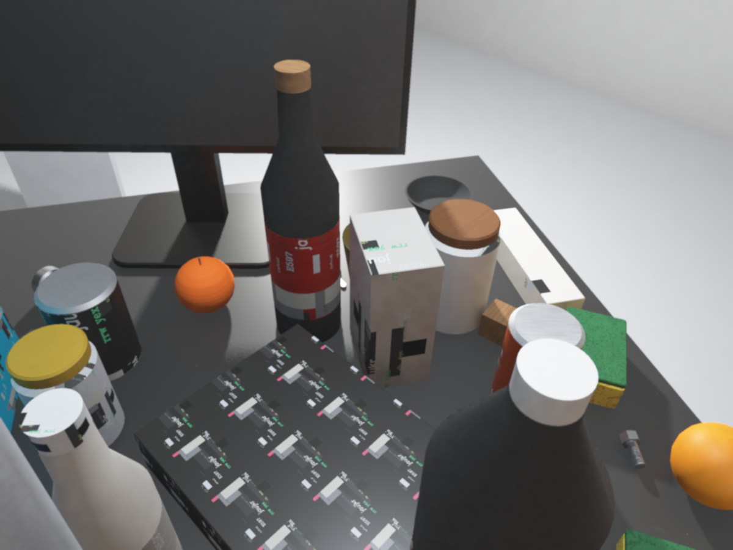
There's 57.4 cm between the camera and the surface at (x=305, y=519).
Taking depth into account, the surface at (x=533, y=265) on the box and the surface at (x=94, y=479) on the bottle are 71.3 cm apart.
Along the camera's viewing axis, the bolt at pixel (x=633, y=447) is 70.9 cm out.
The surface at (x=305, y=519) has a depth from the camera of 57.4 cm.
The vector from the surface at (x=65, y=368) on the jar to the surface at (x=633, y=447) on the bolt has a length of 67.8 cm.
